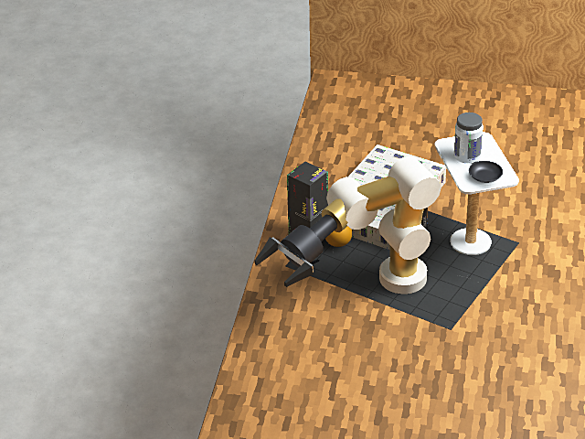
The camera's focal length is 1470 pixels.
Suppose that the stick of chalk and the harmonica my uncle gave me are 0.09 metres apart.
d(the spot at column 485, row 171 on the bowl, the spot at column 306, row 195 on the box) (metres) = 0.43
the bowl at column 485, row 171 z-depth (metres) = 3.42
